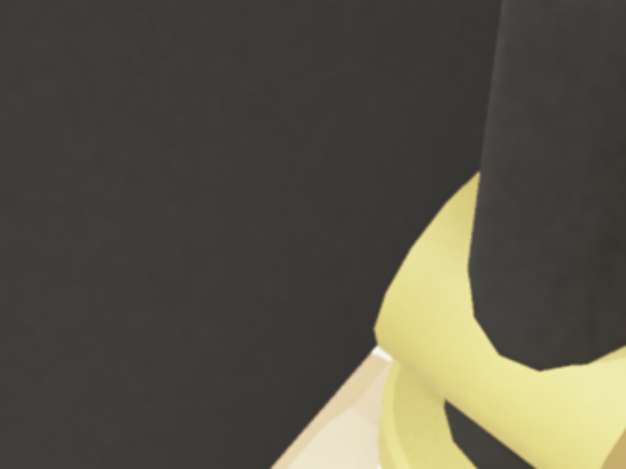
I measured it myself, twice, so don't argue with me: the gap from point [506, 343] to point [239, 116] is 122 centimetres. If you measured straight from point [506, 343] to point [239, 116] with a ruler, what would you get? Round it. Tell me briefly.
The straight-line distance between point [506, 343] and point [239, 116] is 122 centimetres.
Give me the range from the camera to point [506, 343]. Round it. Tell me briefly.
The range from the camera to point [506, 343] is 63 centimetres.
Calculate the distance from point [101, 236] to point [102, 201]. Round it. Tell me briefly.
In the real scene, point [101, 236] and point [102, 201] are separated by 4 centimetres, point to point.
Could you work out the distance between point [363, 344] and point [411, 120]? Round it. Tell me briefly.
The straight-line distance between point [363, 344] and point [411, 120] is 26 centimetres.
